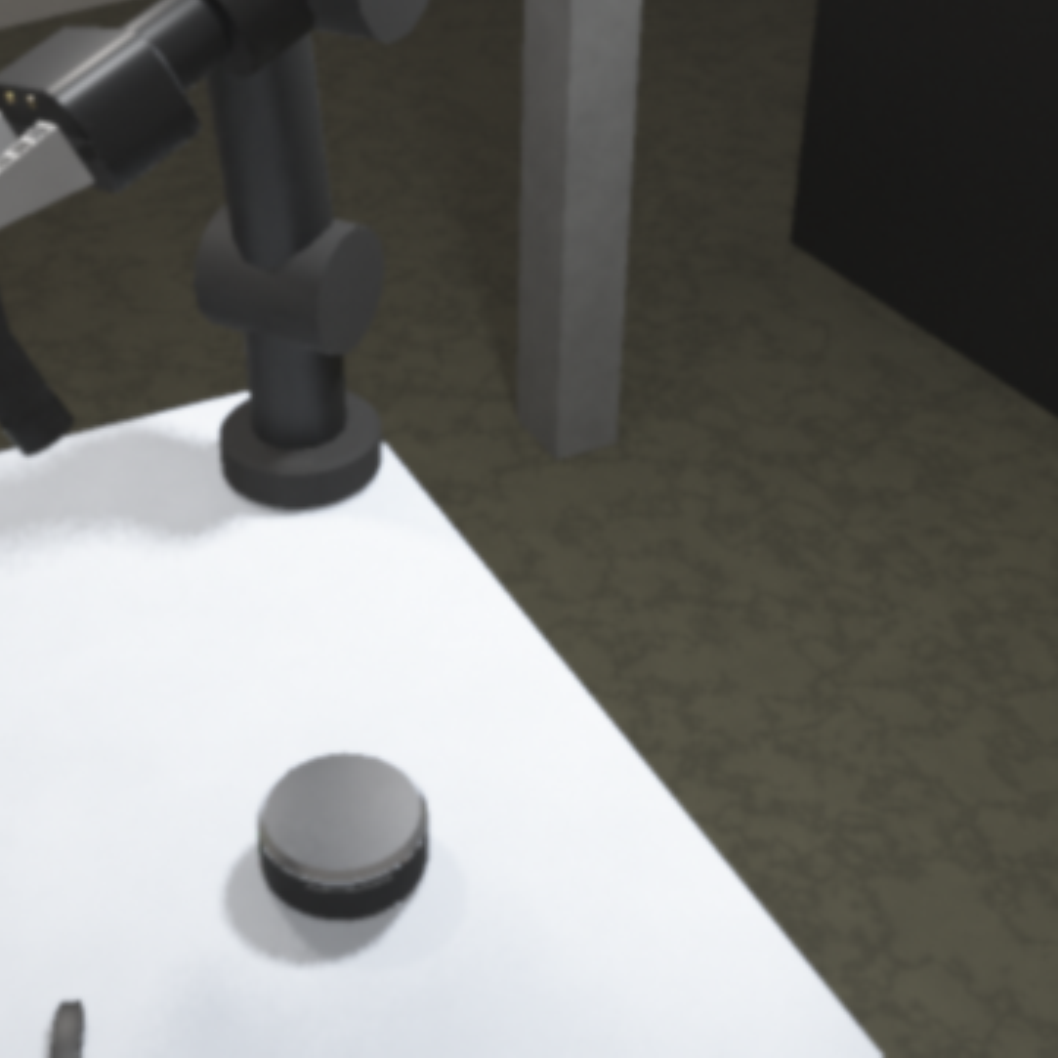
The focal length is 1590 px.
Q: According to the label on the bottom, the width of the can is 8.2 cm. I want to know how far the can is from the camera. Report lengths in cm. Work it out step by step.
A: Real size = 8.2 cm (your figure)
Opposite edges: (259, 838), (429, 838)
Size in pixels = 429 − 259 = 170 px
Distance from the camera = focal length × real size ÷ size in pixels = 1590 × 8.2 ÷ 170 = 76.7 cm
